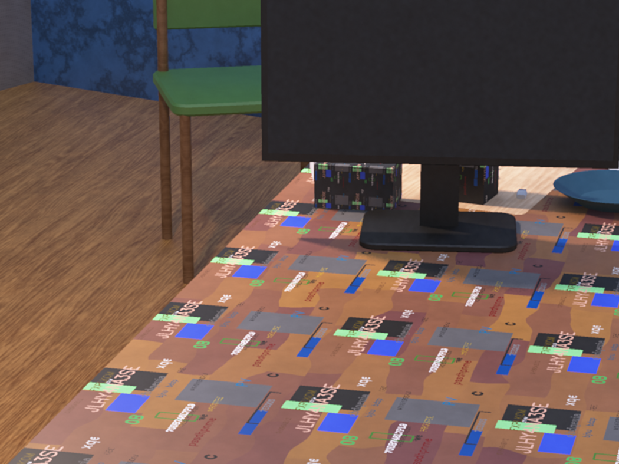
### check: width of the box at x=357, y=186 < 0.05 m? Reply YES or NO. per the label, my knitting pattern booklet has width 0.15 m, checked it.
NO

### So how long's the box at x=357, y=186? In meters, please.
0.13 m

